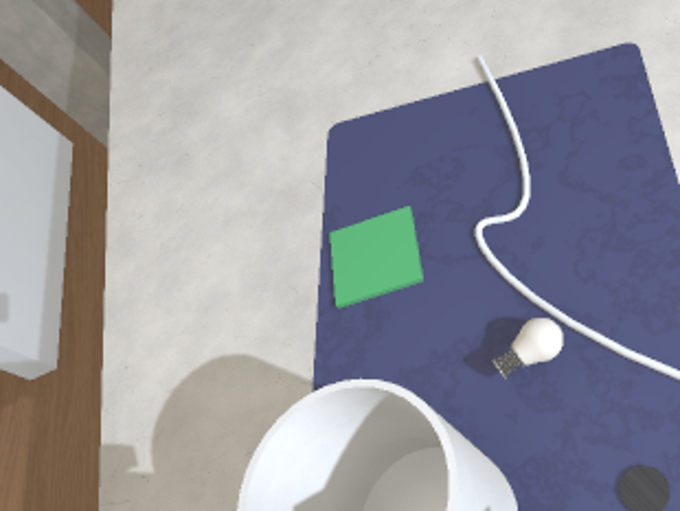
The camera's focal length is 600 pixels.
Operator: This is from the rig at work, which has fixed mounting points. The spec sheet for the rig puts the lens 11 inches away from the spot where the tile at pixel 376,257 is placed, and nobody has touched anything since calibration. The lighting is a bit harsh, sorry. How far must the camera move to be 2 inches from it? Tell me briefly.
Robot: Going by the figure you gave, it's 9 inches.
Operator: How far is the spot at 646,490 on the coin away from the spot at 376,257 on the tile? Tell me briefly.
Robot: It comes to 6 inches.
